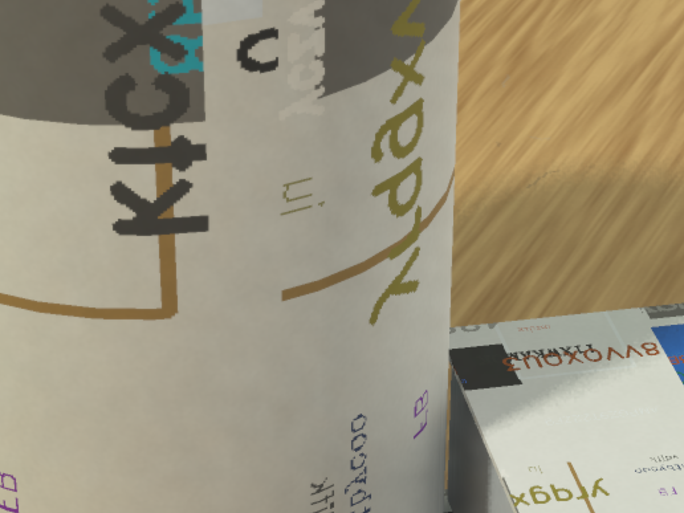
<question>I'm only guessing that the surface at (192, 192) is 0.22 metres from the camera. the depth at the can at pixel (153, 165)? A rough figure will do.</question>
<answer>Around 0.24 metres</answer>
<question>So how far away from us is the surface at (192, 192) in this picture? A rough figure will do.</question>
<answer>Around 0.25 metres</answer>
